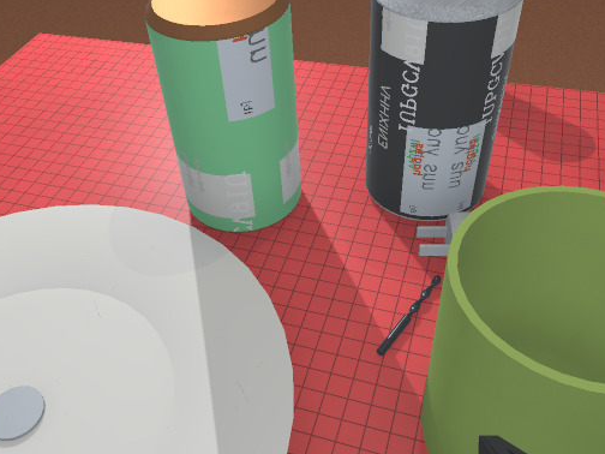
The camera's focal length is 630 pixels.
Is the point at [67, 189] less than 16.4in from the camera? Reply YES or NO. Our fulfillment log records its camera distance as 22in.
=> NO
